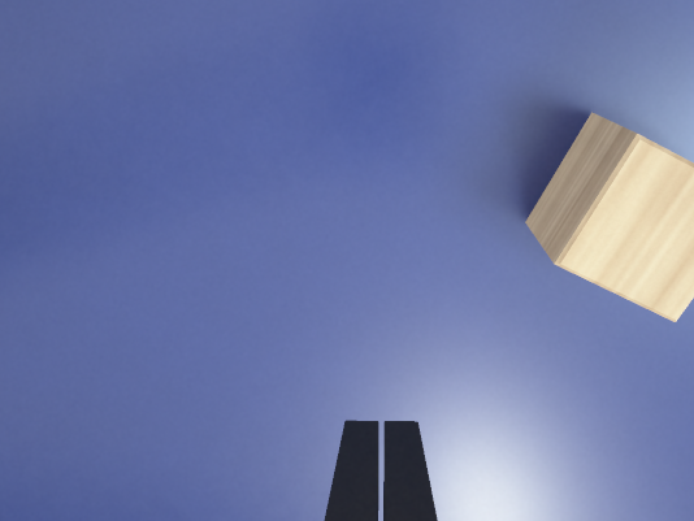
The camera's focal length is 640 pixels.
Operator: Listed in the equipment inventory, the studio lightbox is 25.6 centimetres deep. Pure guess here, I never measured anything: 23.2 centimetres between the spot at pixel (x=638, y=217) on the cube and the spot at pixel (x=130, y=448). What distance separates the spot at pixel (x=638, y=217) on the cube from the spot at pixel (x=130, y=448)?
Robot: Around 23.8 centimetres.
